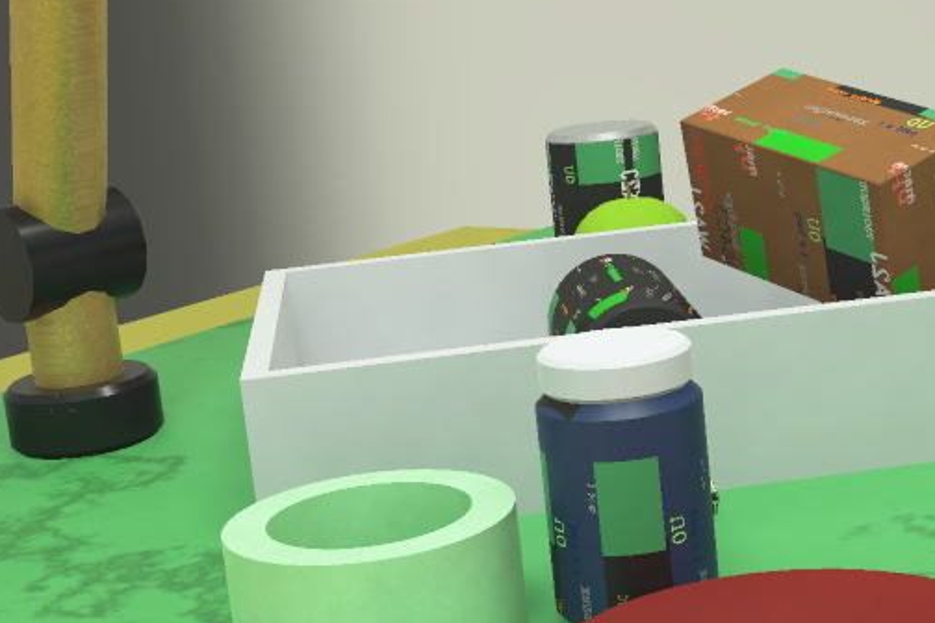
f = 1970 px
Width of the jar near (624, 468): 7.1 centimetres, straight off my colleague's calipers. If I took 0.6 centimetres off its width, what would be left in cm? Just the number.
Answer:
6.5
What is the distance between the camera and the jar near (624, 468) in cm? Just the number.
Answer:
83.9
